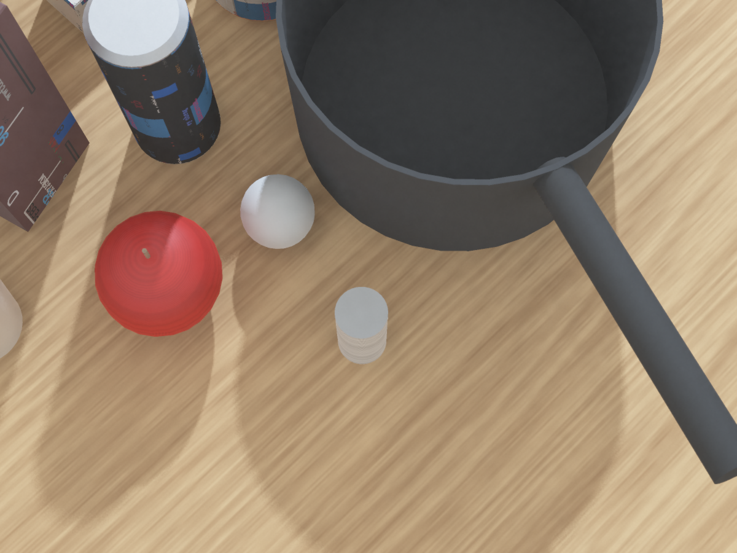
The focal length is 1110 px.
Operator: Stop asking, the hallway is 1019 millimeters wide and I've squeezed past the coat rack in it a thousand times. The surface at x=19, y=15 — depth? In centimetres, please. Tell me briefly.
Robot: The camera is separated from the surface at x=19, y=15 by 70.3 cm.
